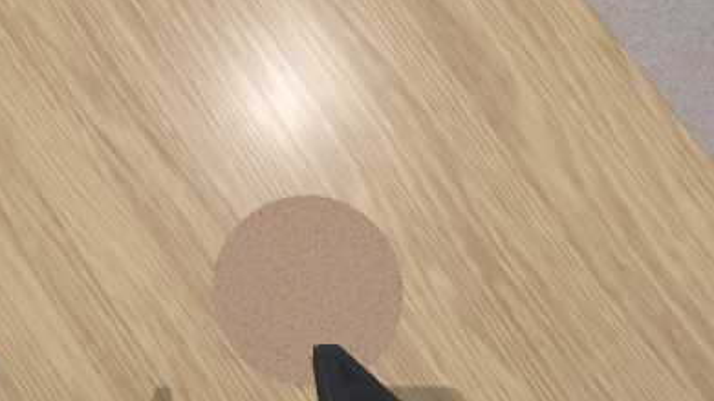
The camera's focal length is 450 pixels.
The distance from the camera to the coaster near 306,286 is 8.1 inches.
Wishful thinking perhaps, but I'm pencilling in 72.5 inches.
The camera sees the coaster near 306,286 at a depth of 8.1 inches.
